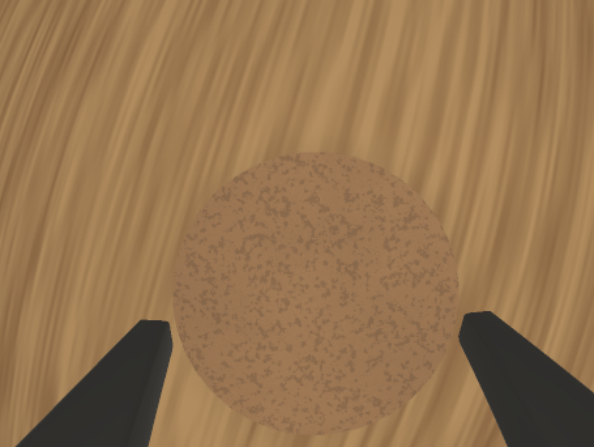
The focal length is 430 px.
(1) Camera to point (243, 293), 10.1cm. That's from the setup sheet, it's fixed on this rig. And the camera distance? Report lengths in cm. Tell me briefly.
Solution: Depth: 10.1 cm.
